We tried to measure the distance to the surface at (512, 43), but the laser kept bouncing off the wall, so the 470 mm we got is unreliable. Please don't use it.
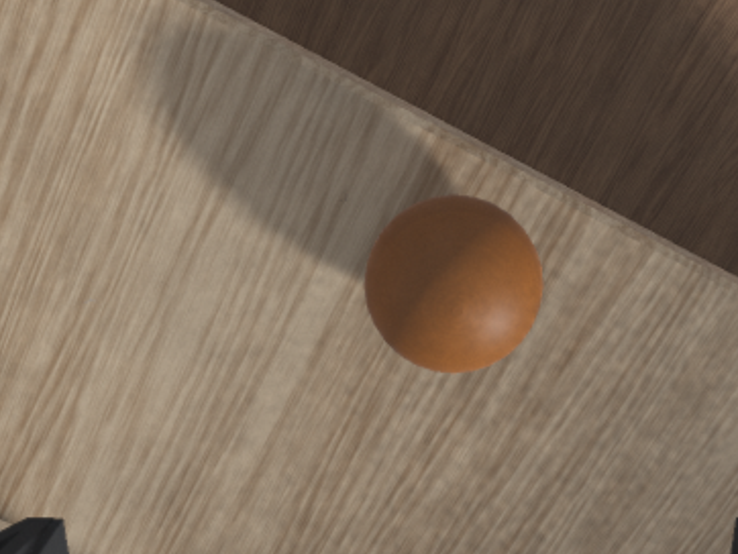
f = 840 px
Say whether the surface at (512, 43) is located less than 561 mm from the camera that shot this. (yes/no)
no
